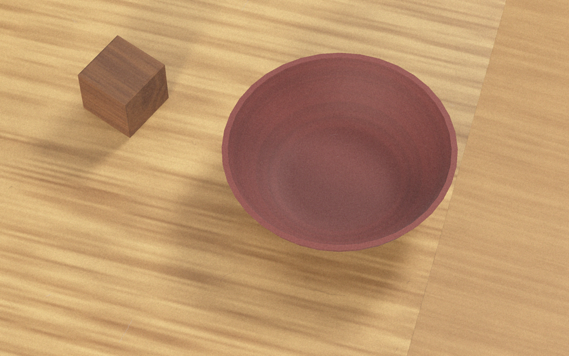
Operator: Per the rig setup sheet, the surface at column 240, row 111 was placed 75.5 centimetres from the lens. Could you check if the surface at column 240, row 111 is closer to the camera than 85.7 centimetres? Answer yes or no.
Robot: Yes
